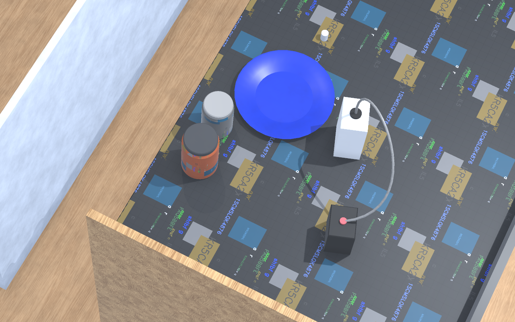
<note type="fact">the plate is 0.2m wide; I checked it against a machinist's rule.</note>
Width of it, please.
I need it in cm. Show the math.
True size ≈ 20.0 cm (from the question)
There's nothing to calculate: the width is 20.0 cm.
